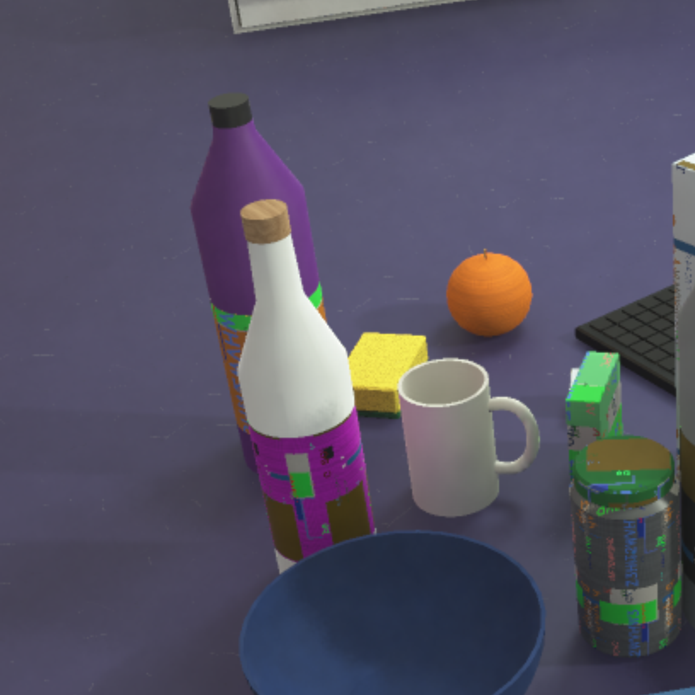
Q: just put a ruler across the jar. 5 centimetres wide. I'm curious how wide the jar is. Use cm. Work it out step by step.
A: True size ≈ 5.0 cm (as stated)
So the width is 5.0 cm.
